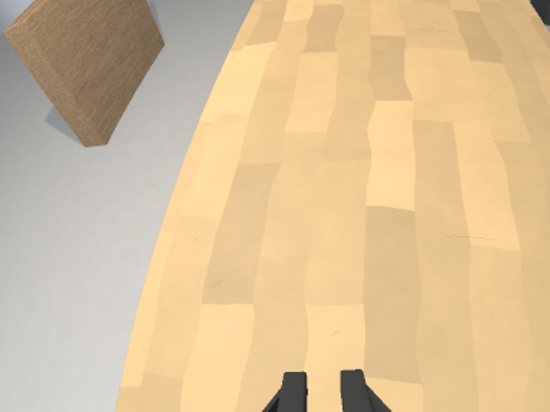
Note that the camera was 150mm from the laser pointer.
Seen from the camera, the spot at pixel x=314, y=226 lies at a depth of 389mm.
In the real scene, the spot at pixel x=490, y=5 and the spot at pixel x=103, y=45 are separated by 1707mm, point to point.
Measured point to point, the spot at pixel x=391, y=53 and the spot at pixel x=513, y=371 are 459mm apart.
